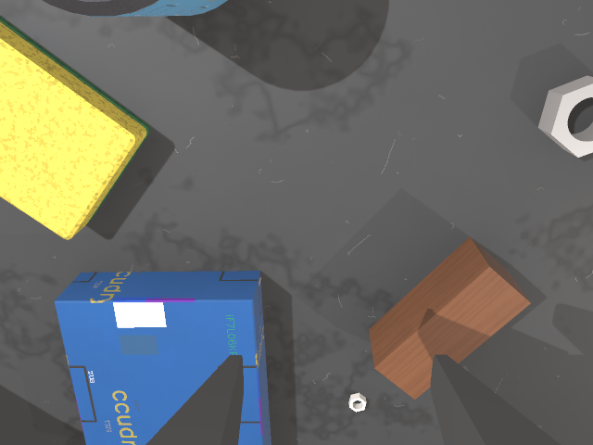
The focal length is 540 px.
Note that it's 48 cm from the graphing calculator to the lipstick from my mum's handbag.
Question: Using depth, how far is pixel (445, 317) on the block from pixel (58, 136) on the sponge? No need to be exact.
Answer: 21 cm.

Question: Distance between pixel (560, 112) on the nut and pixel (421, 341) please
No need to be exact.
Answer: 13 cm.

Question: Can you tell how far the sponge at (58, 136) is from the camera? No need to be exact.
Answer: 26 cm.

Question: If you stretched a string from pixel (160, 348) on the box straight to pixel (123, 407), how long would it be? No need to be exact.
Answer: 5 cm.

